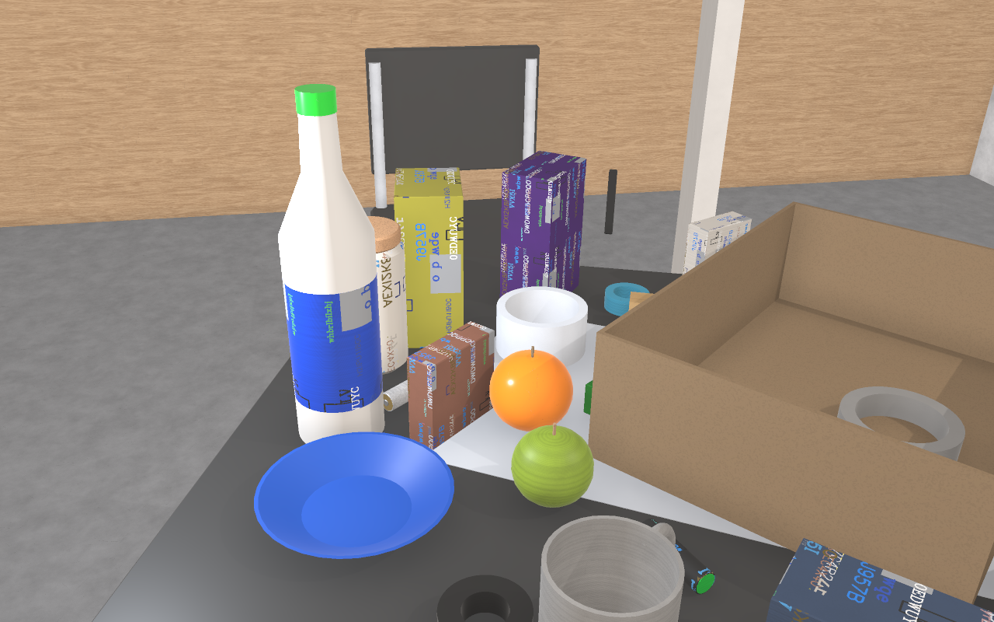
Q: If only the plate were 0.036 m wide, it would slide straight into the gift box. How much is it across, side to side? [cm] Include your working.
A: Distance ≈ 66.5 cm
Edge pixels: (254, 501), (453, 489)
Size in the image = sqrt((453 - 254)^2 + (501 - 489)^2) = 199 px
Focal length ≈ 870 px
True size = distance * size in the image / focal length = 66.5 * 199 / 870 = 15.2 cm
